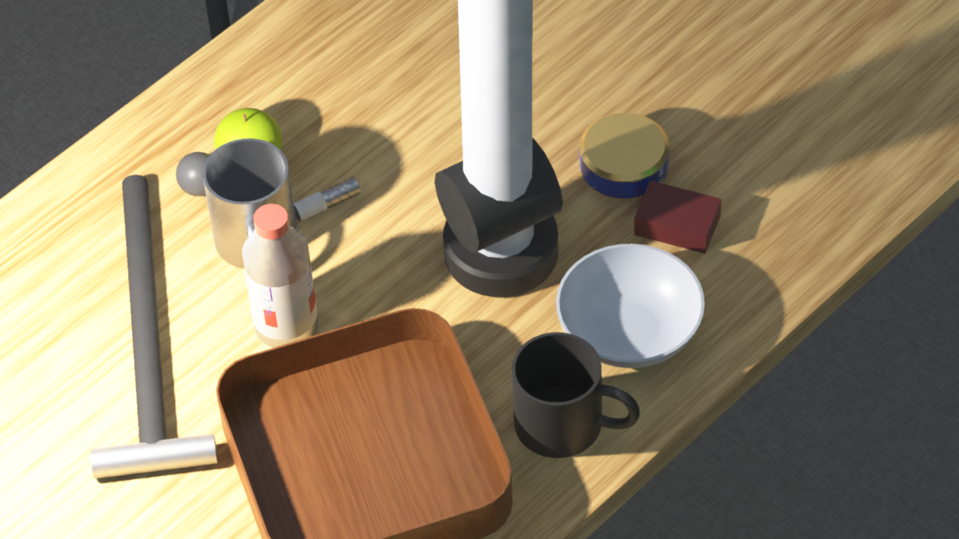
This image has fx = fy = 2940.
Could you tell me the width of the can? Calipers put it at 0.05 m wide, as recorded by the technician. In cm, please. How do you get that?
Physical span: about 5.0 cm (given)
So the width is 5.0 cm.
